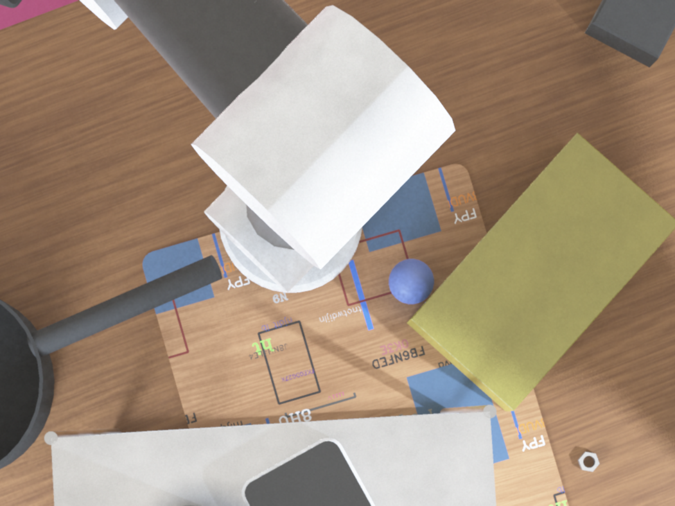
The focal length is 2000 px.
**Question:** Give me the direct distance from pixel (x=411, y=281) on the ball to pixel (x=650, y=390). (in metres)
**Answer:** Approx. 0.24 metres

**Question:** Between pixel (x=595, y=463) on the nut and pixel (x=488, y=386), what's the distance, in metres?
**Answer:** Approx. 0.14 metres

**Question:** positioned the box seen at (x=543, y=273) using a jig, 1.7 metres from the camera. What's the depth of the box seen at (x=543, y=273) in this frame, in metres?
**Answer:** 1.7 metres

